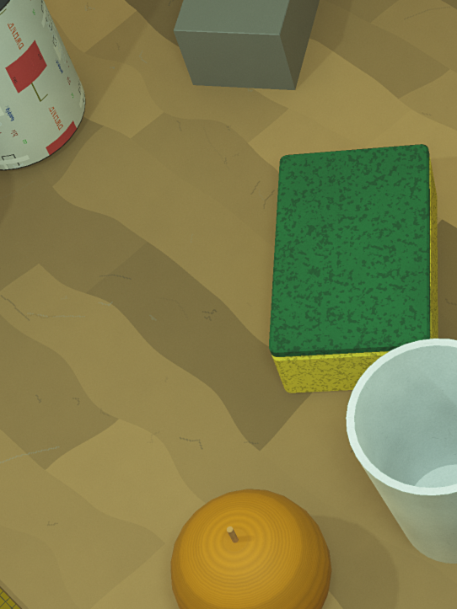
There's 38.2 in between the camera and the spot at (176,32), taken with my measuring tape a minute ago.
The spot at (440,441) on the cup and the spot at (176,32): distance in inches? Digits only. 12.6
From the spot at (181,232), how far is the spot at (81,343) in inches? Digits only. 3.6
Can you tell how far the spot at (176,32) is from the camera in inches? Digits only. 38.2
